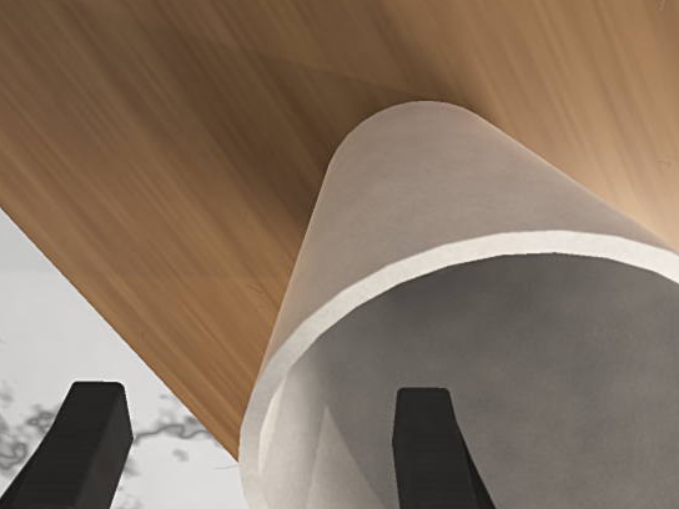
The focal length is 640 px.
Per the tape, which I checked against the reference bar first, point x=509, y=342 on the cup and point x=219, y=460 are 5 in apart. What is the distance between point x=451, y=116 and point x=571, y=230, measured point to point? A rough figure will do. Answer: about 3 in
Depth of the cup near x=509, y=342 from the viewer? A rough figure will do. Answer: about 6 in
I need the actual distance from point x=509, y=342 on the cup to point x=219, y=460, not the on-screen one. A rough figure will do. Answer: 5 in
